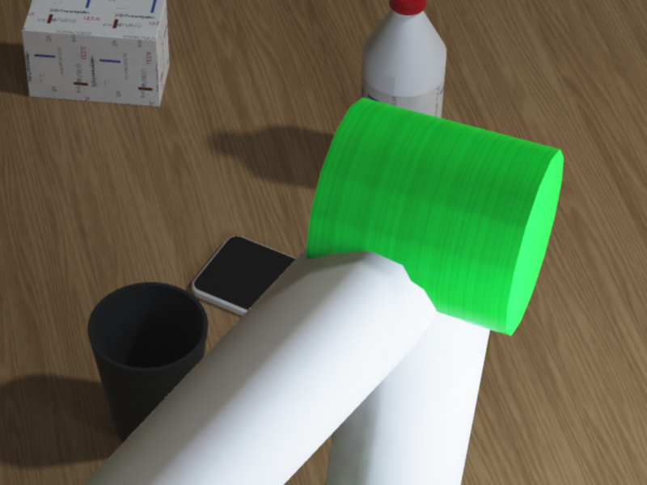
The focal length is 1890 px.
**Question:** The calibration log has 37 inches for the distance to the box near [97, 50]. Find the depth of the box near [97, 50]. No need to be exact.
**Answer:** The answer is 37 inches.

